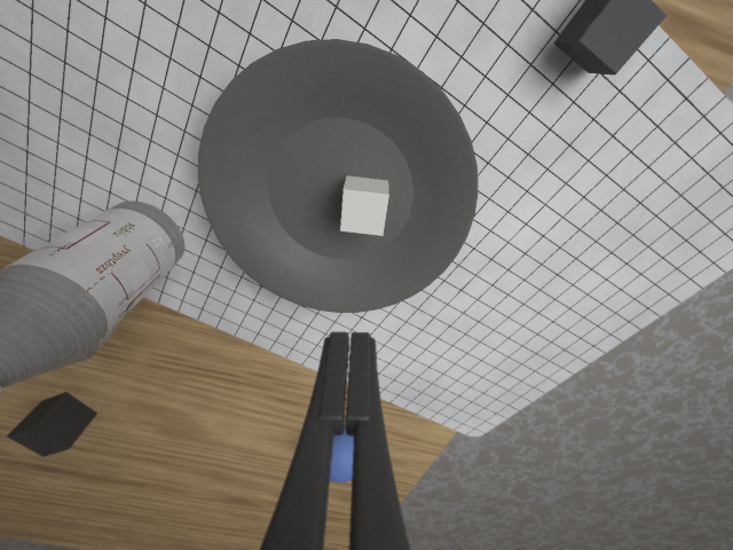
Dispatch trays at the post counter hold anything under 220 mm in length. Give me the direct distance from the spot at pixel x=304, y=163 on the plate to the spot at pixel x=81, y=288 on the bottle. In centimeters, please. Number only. 14.4
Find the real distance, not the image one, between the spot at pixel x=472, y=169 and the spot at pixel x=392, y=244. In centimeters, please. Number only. 7.9
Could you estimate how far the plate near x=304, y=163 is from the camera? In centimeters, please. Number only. 22.2
